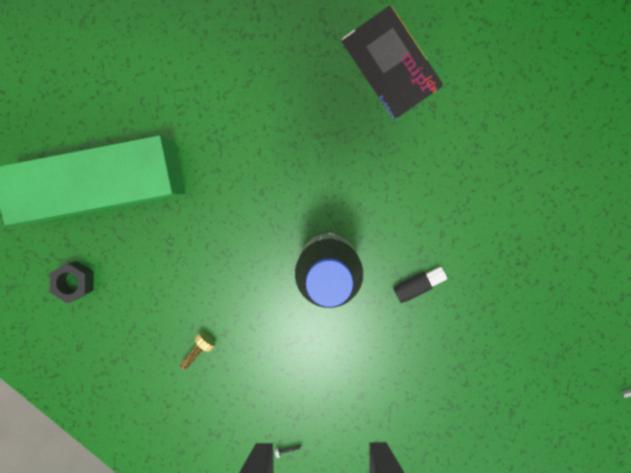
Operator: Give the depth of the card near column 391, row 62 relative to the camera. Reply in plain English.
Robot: The card near column 391, row 62 has a depth from the camera of 42cm.
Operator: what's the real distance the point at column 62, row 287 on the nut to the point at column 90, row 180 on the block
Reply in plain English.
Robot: The distance from the point at column 62, row 287 on the nut to the point at column 90, row 180 on the block is 11.1cm.
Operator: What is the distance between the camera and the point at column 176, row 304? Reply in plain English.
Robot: Along the camera's viewing axis, the point at column 176, row 304 is 44.3cm out.
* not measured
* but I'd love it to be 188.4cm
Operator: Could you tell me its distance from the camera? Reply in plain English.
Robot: The camera is separated from the point at column 176, row 304 by 44.3cm.
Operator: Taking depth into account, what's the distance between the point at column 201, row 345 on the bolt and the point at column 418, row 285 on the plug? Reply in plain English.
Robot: As the crow flies, the point at column 201, row 345 on the bolt to the point at column 418, row 285 on the plug is 20.3cm.
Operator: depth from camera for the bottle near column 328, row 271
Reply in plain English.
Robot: The camera depth at the bottle near column 328, row 271 is 30.5cm.
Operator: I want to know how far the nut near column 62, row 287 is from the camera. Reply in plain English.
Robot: The nut near column 62, row 287 is at a depth of 43.5cm.
